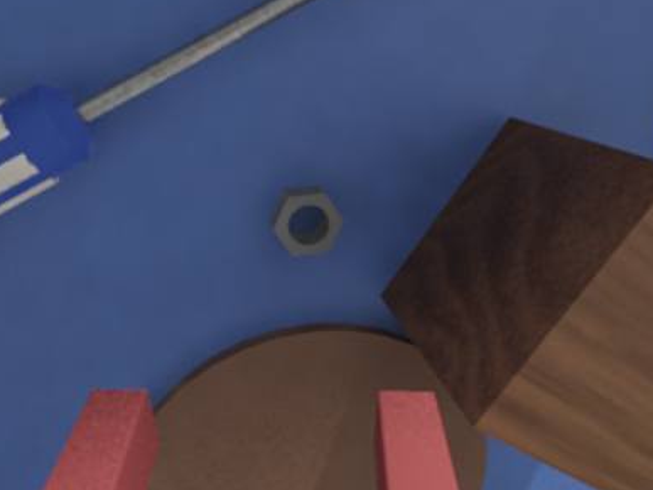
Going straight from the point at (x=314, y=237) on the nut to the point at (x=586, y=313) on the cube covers 2.2 inches.
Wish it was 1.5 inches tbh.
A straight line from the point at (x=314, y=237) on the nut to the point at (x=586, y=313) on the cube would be 2.2 inches long.
